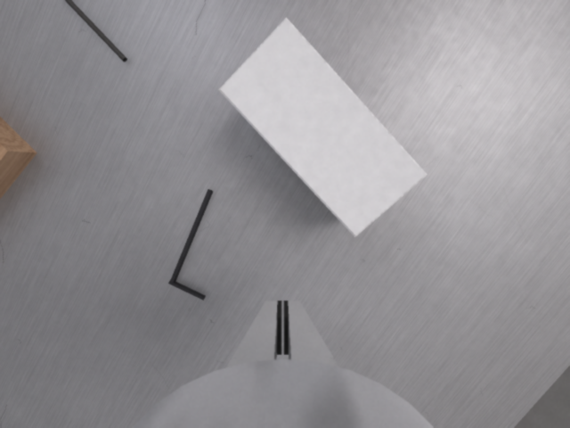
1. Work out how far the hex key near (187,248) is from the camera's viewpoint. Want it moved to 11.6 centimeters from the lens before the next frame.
18.1 centimeters.
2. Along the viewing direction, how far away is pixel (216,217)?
17.9 centimeters.
